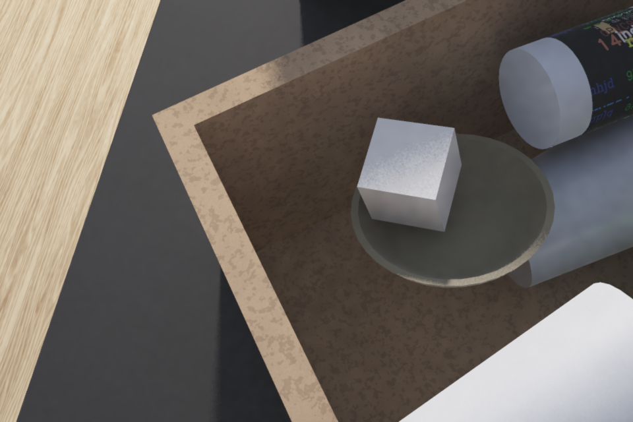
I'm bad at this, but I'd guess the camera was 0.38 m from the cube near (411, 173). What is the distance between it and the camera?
around 0.313 m

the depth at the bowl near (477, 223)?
around 0.344 m

